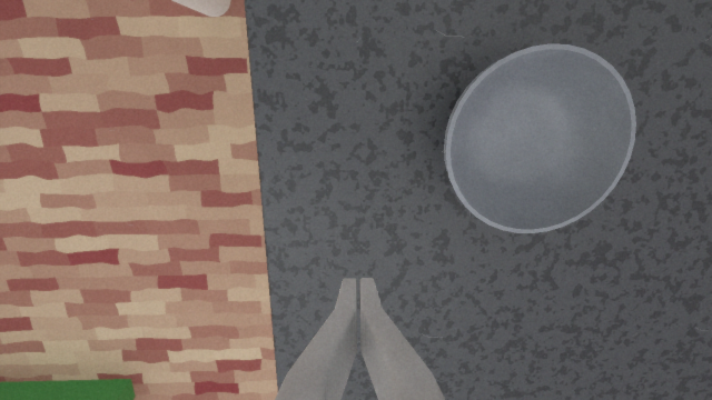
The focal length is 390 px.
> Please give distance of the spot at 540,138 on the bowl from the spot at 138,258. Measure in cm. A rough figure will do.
Approximately 122 cm
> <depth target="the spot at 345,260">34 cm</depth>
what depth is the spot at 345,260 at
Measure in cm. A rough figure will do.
34 cm
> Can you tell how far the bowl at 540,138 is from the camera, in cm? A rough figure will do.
Approximately 31 cm
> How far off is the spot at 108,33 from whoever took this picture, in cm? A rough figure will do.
Approximately 102 cm
